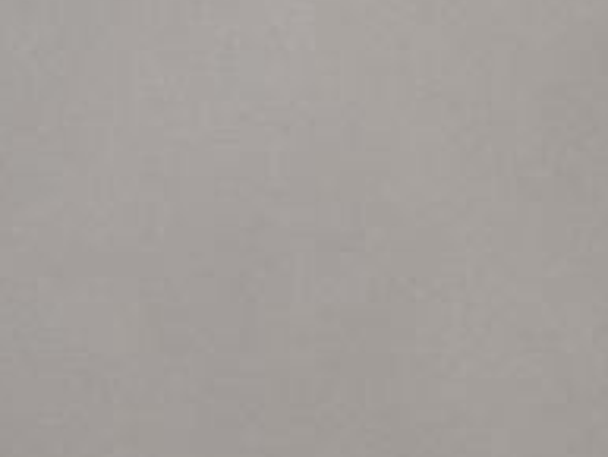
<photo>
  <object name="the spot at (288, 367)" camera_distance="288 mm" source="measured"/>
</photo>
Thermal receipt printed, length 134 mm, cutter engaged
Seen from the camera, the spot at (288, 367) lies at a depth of 288 mm.
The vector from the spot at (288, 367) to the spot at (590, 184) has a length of 75 mm.
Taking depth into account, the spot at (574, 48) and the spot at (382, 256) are 58 mm apart.
